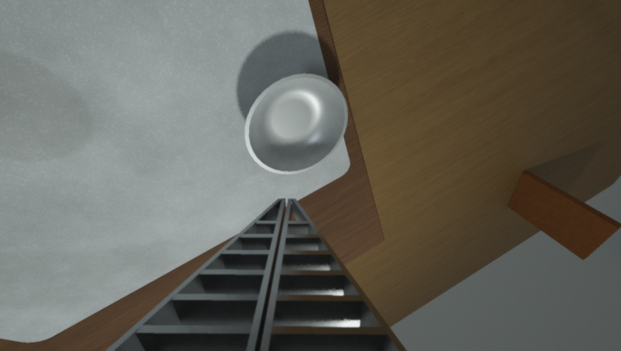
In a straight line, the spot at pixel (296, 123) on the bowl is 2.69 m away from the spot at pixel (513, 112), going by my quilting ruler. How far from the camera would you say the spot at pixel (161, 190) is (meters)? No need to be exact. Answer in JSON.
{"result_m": 0.3}
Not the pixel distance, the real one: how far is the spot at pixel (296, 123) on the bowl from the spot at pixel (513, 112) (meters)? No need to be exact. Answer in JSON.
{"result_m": 2.69}
